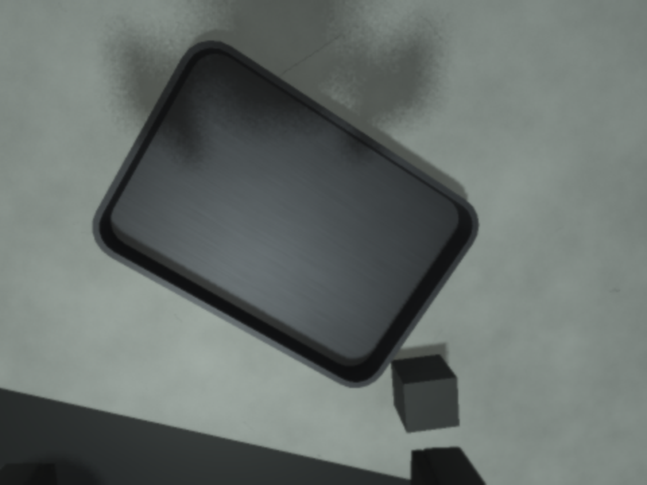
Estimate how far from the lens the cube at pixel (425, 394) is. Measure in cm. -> approximately 29.3 centimetres
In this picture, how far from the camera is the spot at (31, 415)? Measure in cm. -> approximately 30.2 centimetres
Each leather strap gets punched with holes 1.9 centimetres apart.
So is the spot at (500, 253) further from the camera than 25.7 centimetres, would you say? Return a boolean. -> true
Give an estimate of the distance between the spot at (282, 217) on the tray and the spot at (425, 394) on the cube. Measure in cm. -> approximately 12.6 centimetres
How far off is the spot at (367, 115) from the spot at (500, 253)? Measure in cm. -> approximately 11.4 centimetres
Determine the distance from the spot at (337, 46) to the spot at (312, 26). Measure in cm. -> approximately 1.7 centimetres
